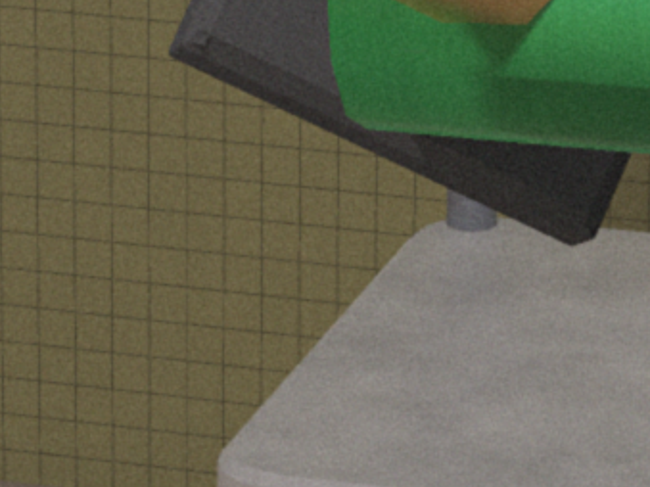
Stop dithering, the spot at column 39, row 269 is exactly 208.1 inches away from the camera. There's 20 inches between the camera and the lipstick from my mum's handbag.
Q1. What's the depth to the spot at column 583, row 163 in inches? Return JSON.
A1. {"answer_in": 64.8}

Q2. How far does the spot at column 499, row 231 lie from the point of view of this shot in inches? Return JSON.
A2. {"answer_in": 162.3}

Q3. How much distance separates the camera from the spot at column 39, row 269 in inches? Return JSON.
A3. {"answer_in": 208.1}

